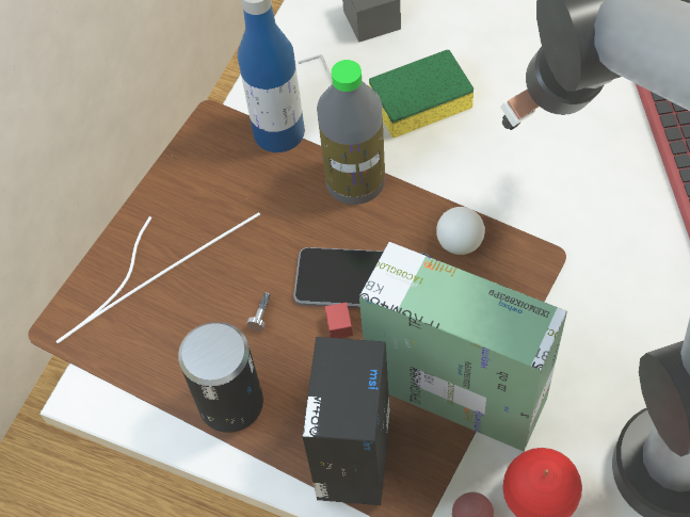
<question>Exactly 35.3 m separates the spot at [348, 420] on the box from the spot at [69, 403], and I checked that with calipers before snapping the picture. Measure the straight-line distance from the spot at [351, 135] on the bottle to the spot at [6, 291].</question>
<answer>approximately 75.6 cm</answer>
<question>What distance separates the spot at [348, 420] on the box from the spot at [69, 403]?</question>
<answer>That 35.3 m doesn't fit this picture. I'd estimate 35.3 cm.</answer>
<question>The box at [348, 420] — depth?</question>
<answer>approximately 100.1 cm</answer>
